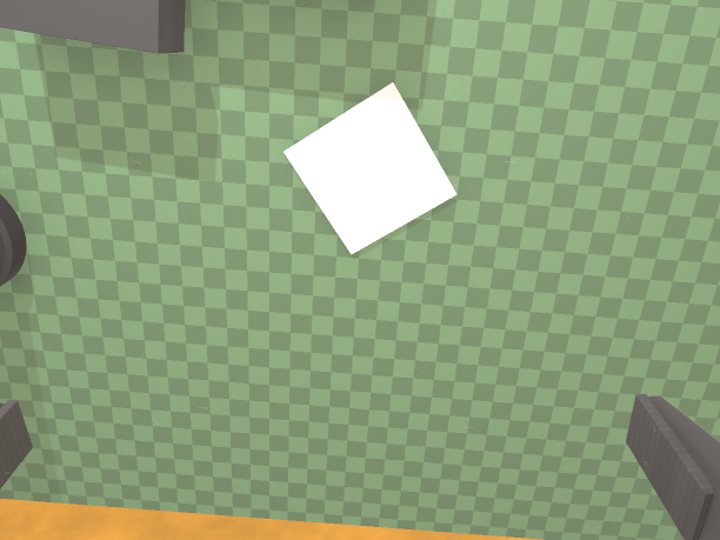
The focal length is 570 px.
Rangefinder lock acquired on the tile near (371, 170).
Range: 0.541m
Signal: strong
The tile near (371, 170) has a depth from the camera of 0.541m.
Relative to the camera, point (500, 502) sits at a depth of 0.688m.
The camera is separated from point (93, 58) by 0.52m.
